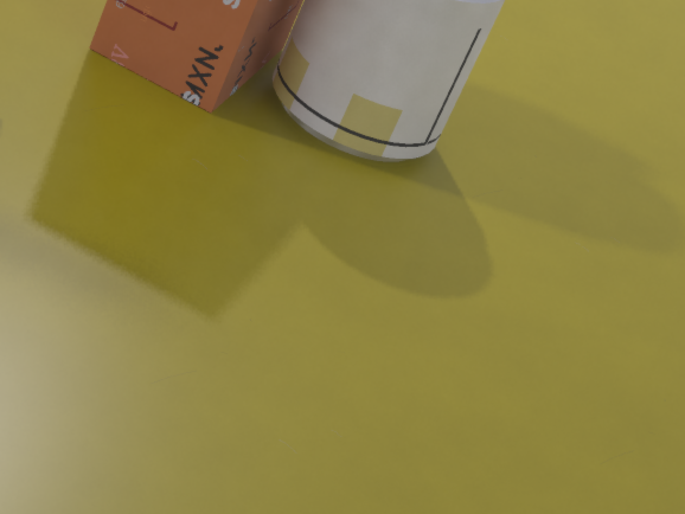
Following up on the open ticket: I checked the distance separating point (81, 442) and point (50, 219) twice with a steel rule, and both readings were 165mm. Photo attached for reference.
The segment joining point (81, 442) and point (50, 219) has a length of 165mm.
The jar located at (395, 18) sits 1176mm from the camera.
